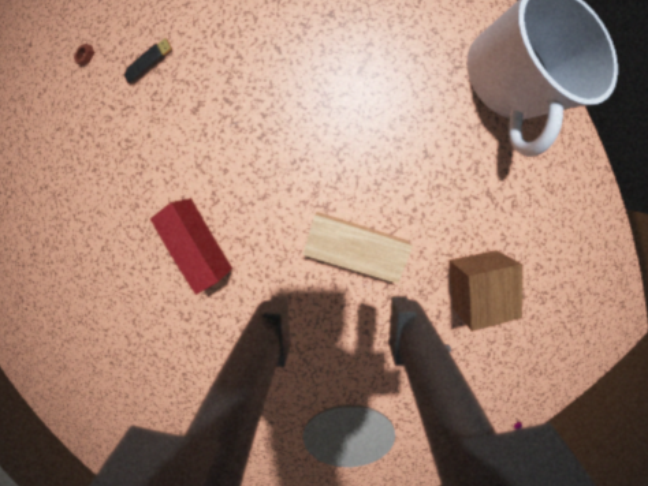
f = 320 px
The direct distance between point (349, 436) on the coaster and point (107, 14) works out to 0.5 m.
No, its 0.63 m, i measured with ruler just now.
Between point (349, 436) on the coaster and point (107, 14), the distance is 0.63 m.
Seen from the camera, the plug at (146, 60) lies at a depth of 0.27 m.
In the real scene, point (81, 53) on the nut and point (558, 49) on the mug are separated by 0.54 m, point to point.
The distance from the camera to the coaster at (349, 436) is 0.36 m.
